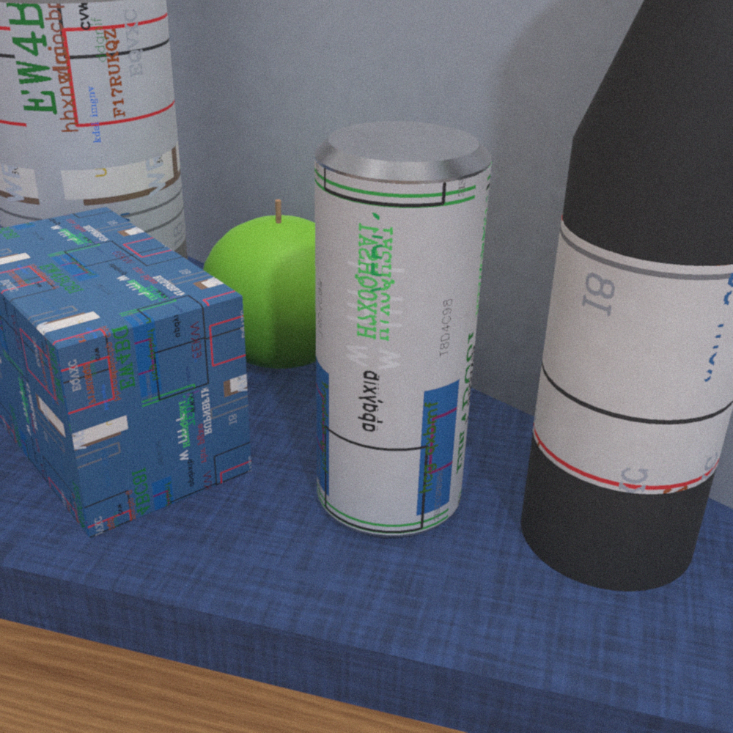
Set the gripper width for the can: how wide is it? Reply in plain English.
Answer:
Close to 51 mm.
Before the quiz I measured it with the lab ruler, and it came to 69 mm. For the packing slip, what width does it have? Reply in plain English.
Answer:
That's given as 69 mm.
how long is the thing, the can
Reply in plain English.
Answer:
It's 187 mm long.
